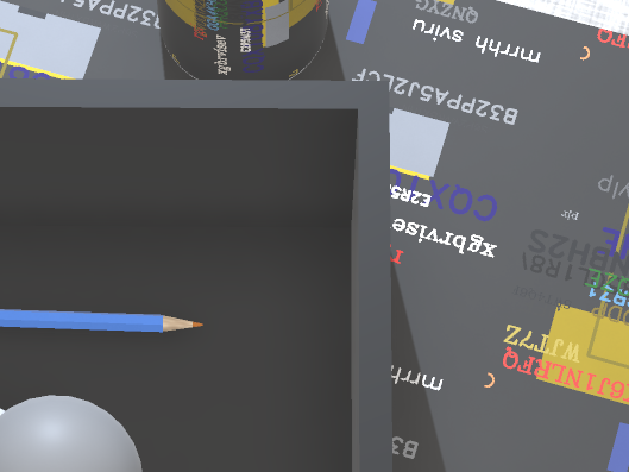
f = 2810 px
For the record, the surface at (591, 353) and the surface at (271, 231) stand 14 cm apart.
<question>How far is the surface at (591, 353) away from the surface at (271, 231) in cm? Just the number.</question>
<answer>14</answer>
